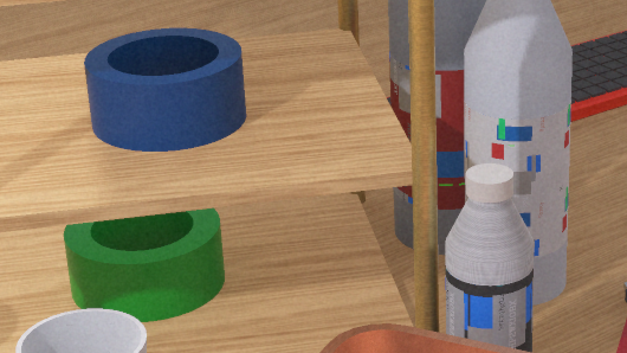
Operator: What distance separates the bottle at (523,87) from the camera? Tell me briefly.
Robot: It's about 1042 mm away.
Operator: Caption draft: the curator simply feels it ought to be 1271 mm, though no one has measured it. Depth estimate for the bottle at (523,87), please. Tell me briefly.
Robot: 1042 mm or so.
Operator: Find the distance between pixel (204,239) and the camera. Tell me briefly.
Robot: About 1113 mm from the camera.
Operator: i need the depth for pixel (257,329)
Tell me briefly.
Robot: Roughly 1088 mm from the viewpoint.
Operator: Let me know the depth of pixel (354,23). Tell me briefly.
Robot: Its depth is about 1213 mm.
